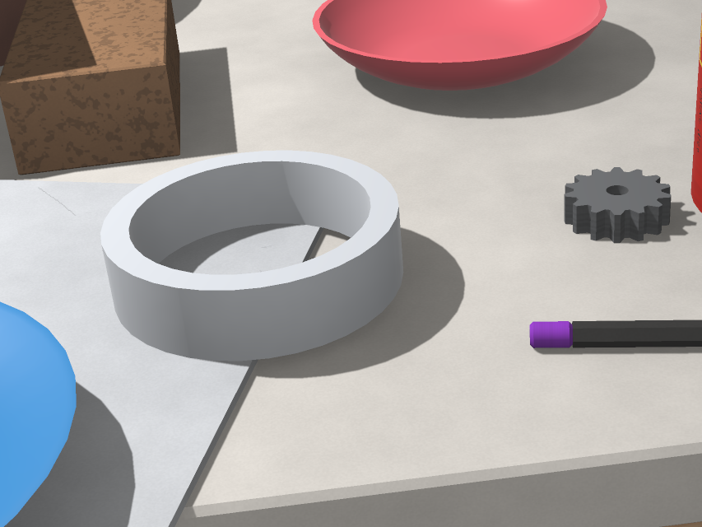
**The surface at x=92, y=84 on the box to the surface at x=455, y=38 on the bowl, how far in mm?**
About 183 millimetres

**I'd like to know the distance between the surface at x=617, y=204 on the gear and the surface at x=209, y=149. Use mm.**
About 174 millimetres

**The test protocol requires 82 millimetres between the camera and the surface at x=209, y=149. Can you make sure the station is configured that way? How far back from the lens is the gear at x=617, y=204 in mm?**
About 411 millimetres

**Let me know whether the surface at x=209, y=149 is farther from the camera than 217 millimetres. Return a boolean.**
True

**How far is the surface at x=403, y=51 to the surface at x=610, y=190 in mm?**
About 176 millimetres

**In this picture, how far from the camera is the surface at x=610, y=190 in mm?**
About 424 millimetres

